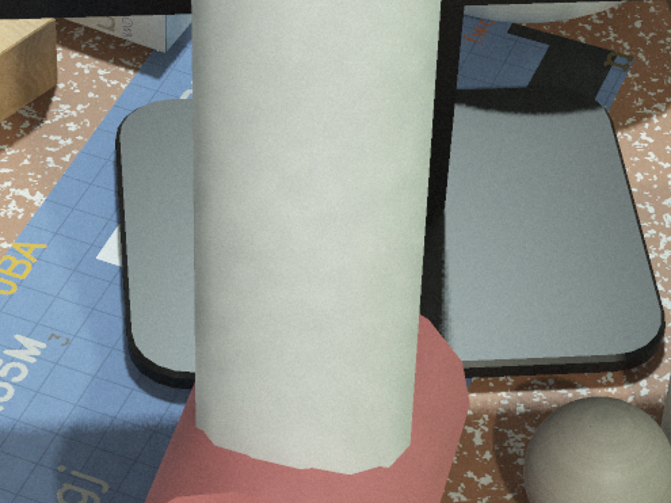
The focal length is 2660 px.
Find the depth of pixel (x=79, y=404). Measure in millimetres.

1053 millimeters.

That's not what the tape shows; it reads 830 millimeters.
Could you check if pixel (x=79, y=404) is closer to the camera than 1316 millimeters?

Yes.

